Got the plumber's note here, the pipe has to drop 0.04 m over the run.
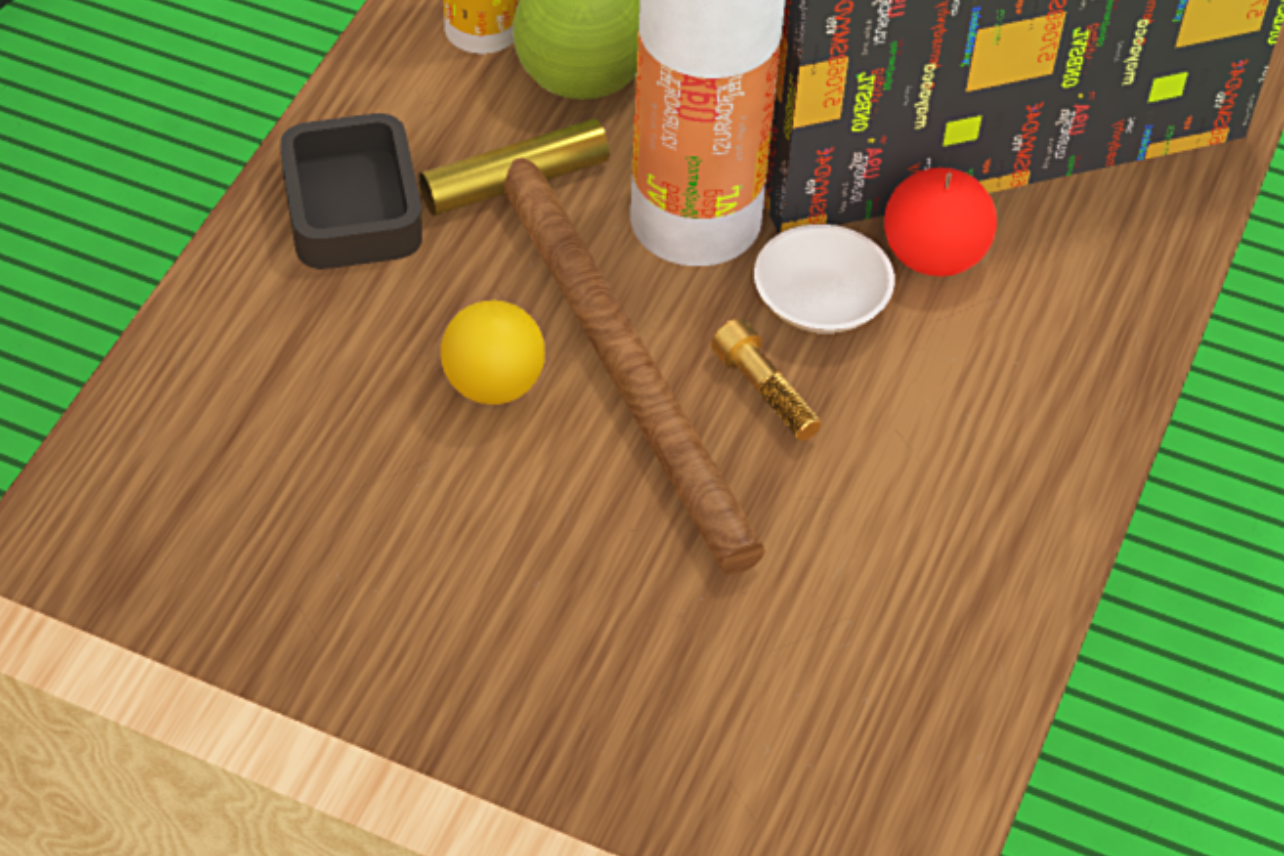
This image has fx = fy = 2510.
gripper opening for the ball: 0.05 m.
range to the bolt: 1.36 m.
